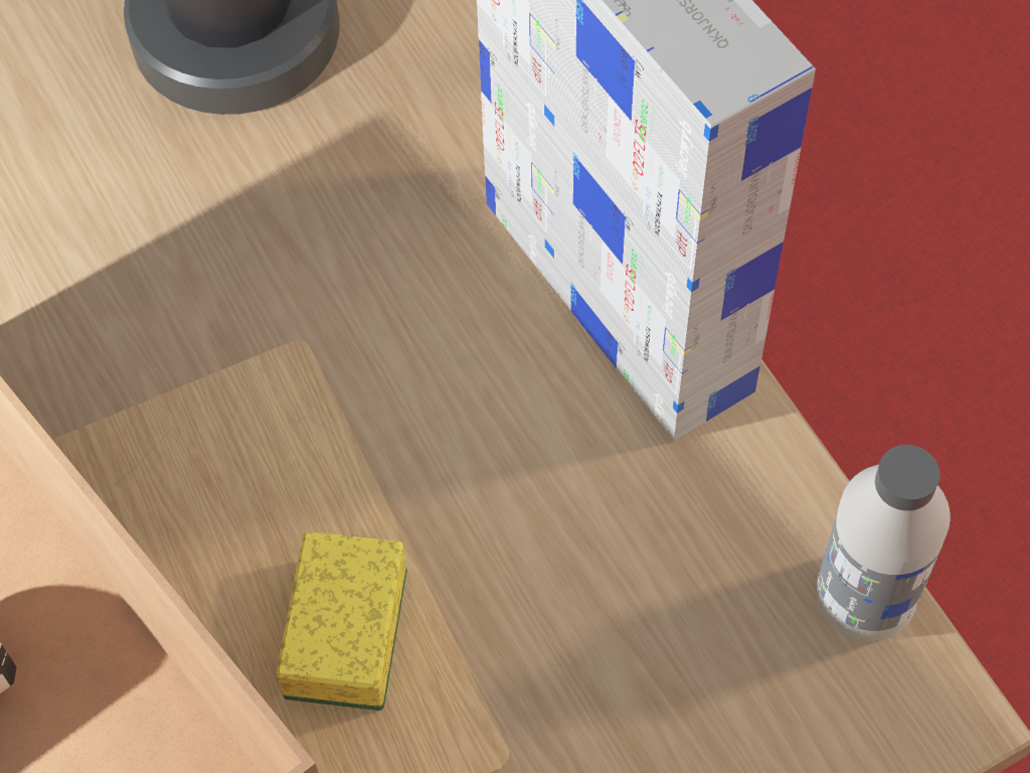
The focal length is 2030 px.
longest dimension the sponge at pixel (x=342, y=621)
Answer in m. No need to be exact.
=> About 0.09 meters.
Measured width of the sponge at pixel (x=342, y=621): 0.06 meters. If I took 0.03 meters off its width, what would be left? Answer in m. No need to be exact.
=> 0.03 meters.
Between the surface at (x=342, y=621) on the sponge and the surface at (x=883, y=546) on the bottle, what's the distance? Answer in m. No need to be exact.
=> About 0.29 meters.
